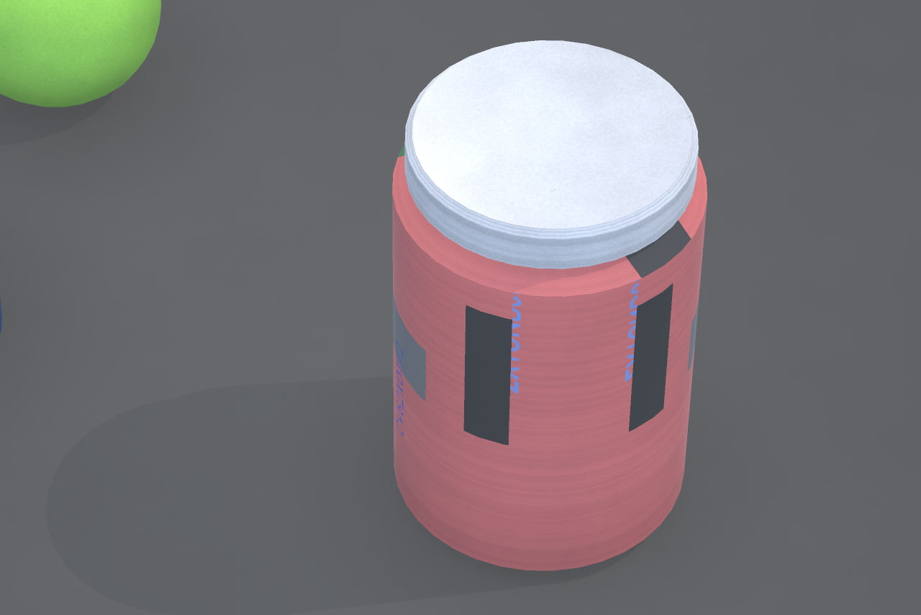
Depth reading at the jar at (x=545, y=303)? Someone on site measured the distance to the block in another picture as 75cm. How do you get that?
Actual size: about 15.6 cm
Edge pixels: (549, 40), (549, 570)
Size in pixels = 570 - 40 = 530 px
Focal length: about 3400 px
Distance from the camera = focal length * actual size / size in pixels = 3400 * 15.6 / 530 = 100.1 cm
